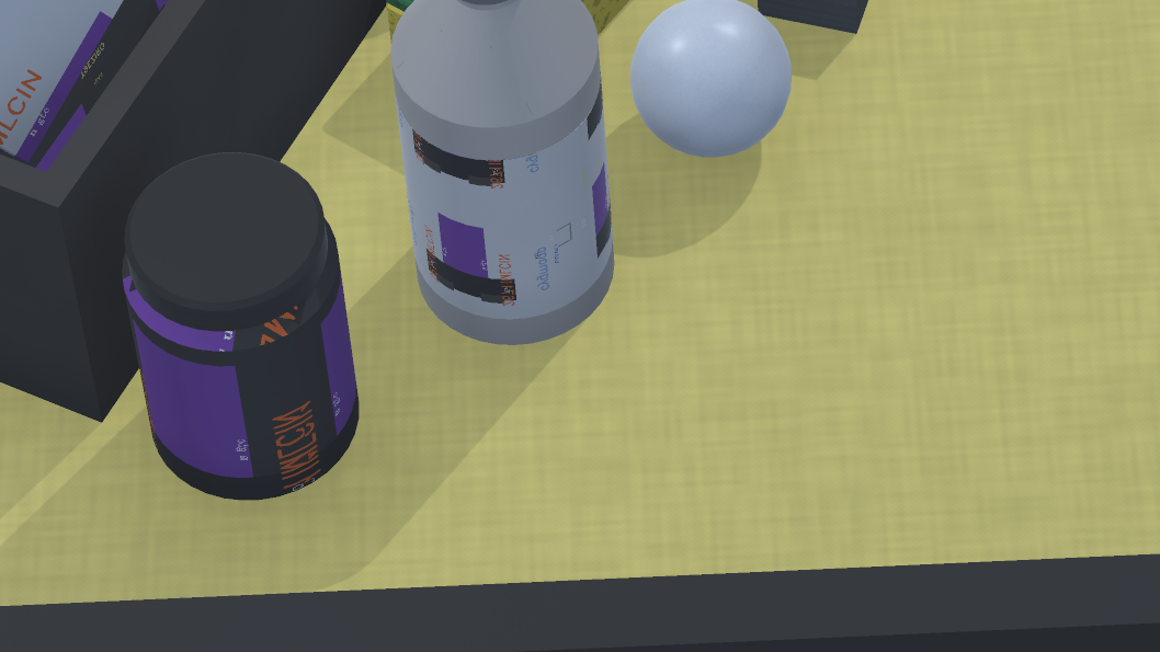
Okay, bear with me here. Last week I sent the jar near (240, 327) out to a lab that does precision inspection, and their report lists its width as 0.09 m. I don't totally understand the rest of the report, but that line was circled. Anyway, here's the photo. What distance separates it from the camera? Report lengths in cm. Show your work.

Actual span = 9.0 cm (as stated)
Edge pixels: (135, 343), (345, 308)
Span in the image = √((345 - 135)² + (343 - 308)²) = 213 px
Focal length ≈ 5390 px
Distance from the camera = focal length × actual span / span in the image = 5390 × 9.0 / 213 = 227.7 cm
